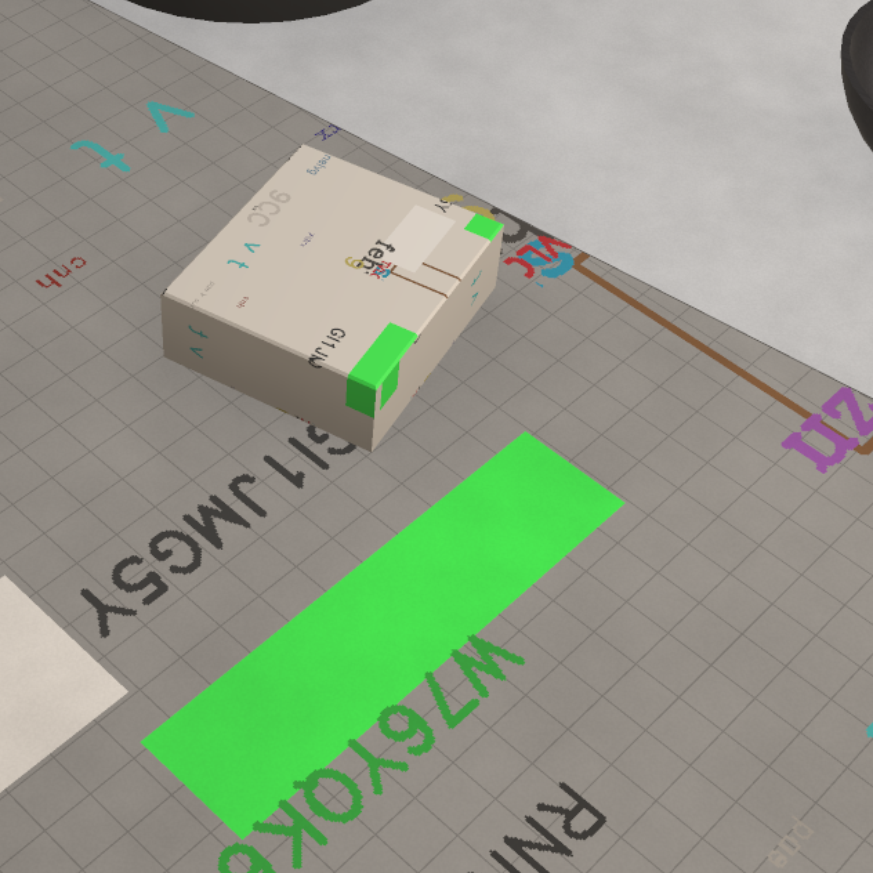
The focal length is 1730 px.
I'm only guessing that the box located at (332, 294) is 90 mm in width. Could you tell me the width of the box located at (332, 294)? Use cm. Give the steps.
Distance from the camera ~ 52.7 cm
Edge pixels: (216, 236), (450, 344)
Span in pixels = sqrt((450 - 216)**2 + (344 - 236)**2) = 258 px
Real span = distance from the camera * span in pixels / focal length = 52.7 * 258 / 1730 = 7.9 cm
